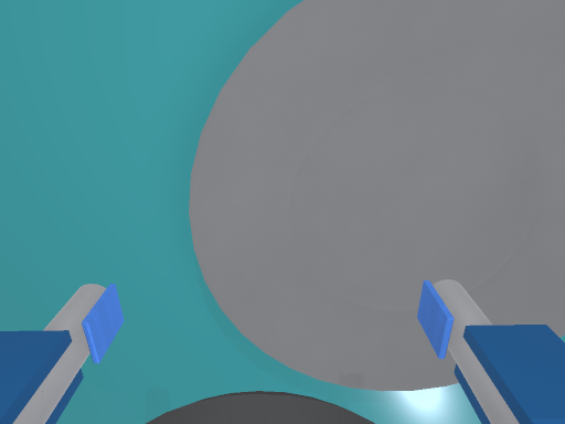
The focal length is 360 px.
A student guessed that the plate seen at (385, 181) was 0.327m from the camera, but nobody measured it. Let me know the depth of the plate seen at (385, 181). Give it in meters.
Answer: The camera is separated from the plate seen at (385, 181) by 0.201 m.
